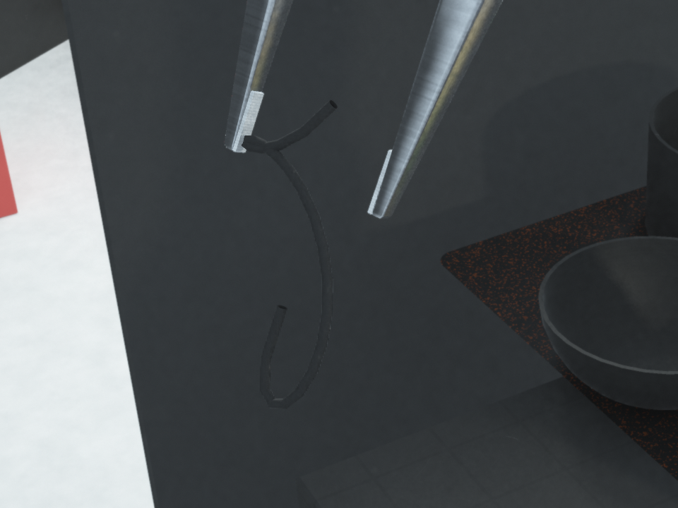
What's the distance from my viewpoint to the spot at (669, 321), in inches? 38.6
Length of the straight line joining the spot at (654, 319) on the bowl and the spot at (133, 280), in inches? 17.7
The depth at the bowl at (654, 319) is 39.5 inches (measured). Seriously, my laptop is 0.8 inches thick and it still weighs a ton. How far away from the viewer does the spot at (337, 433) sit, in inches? 55.1
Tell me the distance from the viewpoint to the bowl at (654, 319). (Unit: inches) 39.5
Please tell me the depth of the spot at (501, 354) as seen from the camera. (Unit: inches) 57.3
